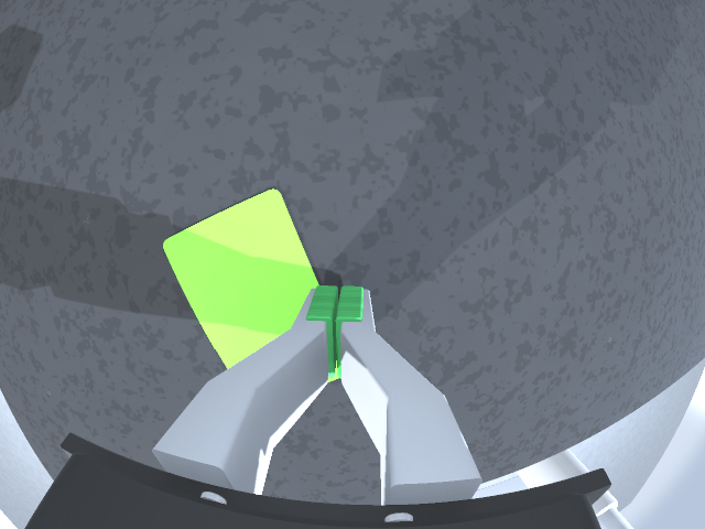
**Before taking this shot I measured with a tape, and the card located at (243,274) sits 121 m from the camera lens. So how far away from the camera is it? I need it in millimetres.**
Roughly 121 mm. The 121 m figure must have the wrong number or unit.

